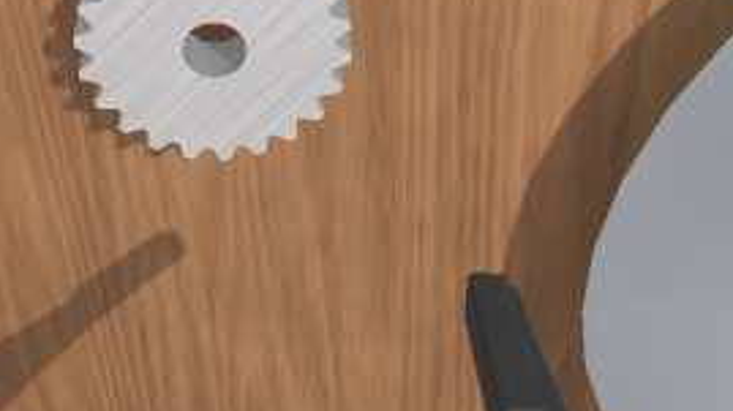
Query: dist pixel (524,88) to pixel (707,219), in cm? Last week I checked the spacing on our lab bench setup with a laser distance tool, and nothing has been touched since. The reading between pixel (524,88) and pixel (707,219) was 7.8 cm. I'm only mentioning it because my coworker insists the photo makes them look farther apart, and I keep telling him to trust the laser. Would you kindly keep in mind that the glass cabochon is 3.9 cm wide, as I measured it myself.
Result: 7.8 cm.
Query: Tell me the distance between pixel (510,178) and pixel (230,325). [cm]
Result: Around 11.3 cm.
